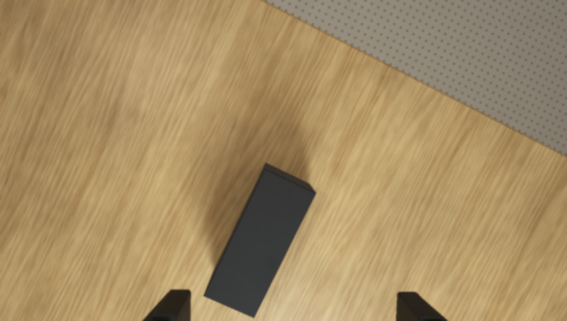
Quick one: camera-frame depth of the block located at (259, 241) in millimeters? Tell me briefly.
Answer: 229 millimeters or so.
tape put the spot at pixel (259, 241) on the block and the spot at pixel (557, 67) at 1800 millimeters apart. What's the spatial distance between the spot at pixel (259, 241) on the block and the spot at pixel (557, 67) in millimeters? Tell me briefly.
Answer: It's 1800 millimeters, as stated.
